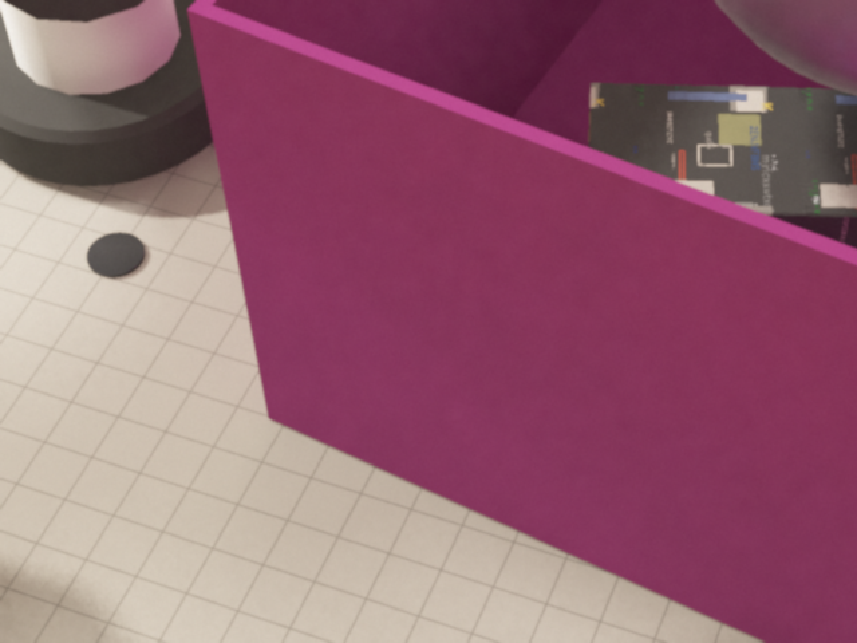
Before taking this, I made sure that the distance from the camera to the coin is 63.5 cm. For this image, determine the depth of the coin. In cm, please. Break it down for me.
Distance from the camera = 63.5 cm (your figure)
So the depth is 63.5 cm.
